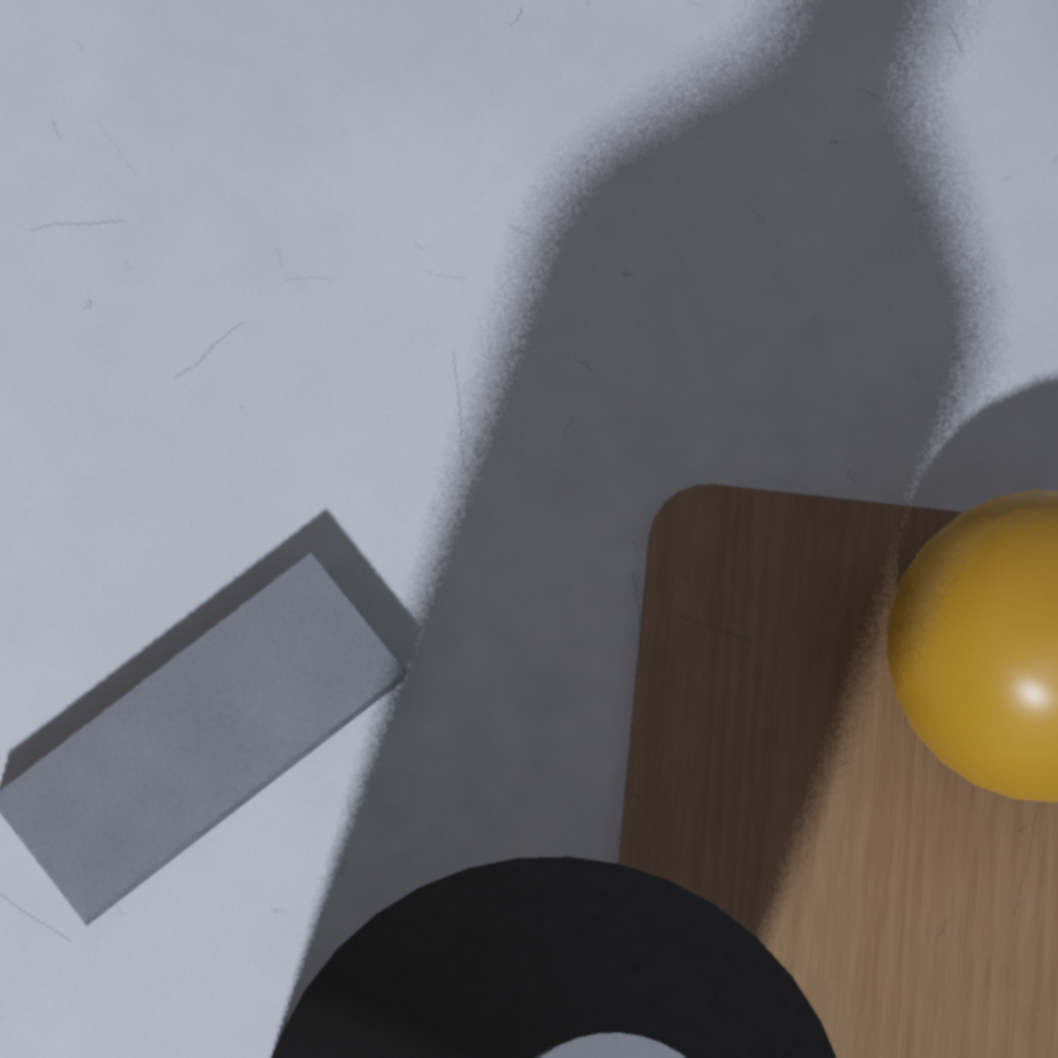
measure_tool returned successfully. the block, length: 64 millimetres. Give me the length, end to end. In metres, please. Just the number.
0.064
